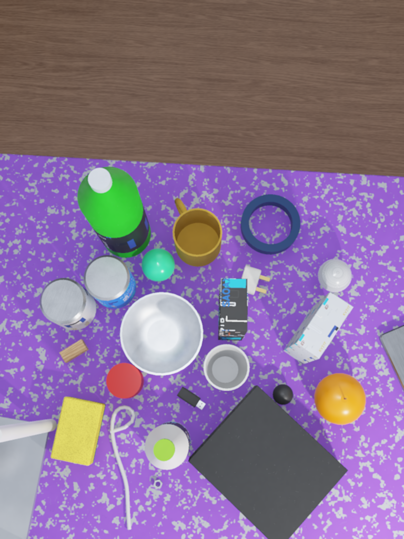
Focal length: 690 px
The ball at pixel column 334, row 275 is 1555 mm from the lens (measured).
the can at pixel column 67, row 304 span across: 99 mm
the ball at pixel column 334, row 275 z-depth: 1555 mm
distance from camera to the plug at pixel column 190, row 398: 1571 mm
